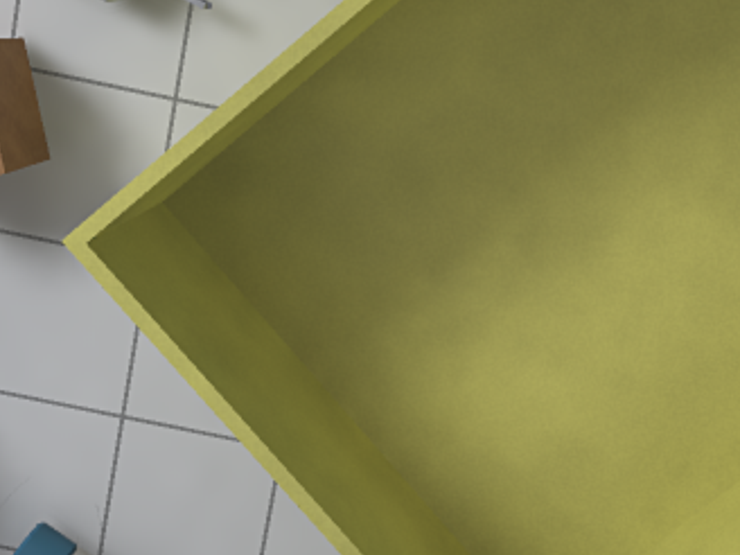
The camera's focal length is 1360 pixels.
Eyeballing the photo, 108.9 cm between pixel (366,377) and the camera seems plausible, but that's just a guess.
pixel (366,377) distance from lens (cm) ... 33
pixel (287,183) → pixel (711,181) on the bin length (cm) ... 10
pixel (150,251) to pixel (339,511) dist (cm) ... 6.9
